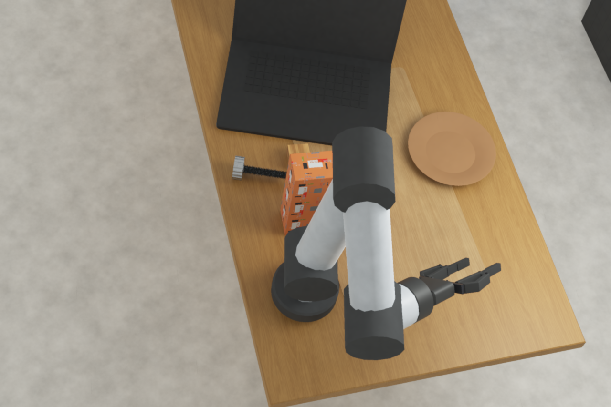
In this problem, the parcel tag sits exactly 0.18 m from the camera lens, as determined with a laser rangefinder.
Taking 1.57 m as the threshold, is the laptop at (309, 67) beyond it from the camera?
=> yes
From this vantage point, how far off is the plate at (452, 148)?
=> 2.24 m
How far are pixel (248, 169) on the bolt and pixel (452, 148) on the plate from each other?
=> 0.44 m
